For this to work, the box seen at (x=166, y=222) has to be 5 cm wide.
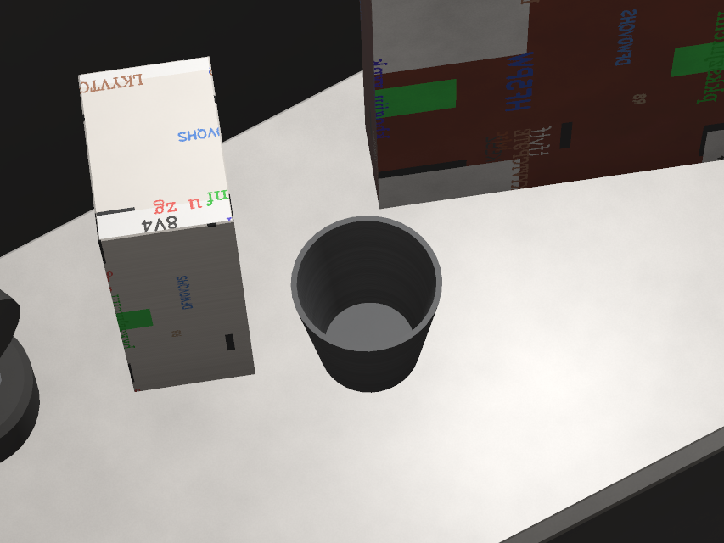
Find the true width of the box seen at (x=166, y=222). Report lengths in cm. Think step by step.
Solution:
Distance from the camera ~ 129.1 cm
Edge pixels: (98, 234), (231, 215)
Size in the image = sqrt((231 - 98)**2 + (234 - 215)**2) = 134 px
Focal length ~ 2740 px
Physical size = distance from the camera * size in the image / focal length = 129.1 * 134 / 2740 = 6.3 cm
